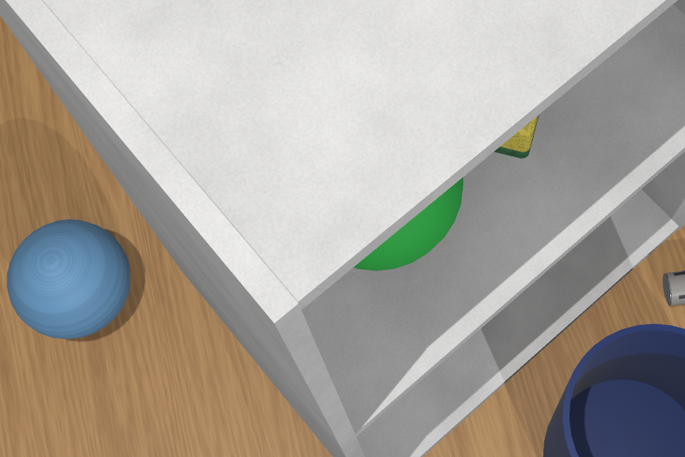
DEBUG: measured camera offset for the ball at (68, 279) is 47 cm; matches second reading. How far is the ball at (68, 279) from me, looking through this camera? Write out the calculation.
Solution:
Depth = 47.0 cm (given)
So the depth is 47.0 cm.
